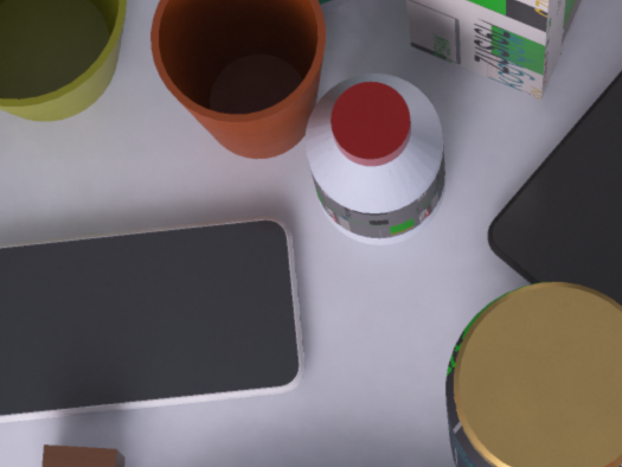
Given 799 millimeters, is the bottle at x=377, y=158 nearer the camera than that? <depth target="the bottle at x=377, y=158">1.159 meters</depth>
nope
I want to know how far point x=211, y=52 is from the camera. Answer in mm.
~1256 millimeters
